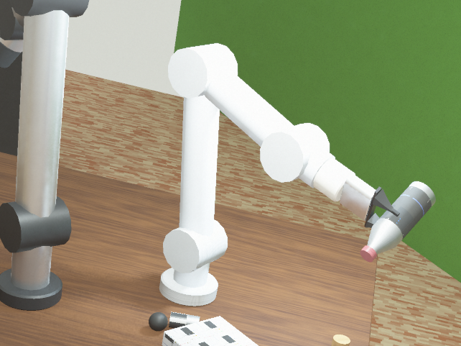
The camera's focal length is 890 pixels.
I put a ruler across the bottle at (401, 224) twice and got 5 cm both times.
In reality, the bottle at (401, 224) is 5 cm wide.
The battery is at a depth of 163 cm.
